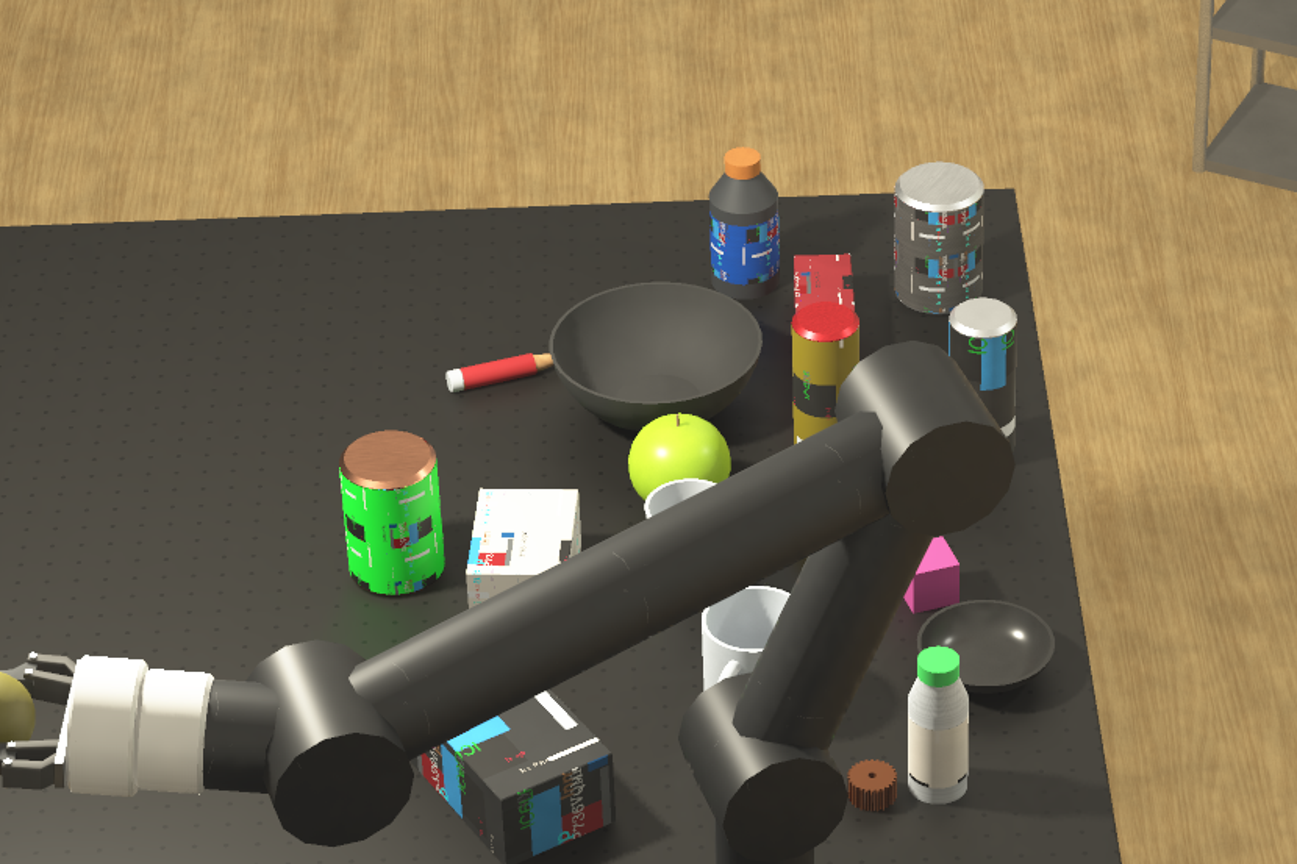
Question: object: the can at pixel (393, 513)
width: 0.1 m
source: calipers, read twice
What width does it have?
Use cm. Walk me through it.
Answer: Real span ≈ 10.0 cm (as stated)
There's nothing to calculate: the width is 10.0 cm.
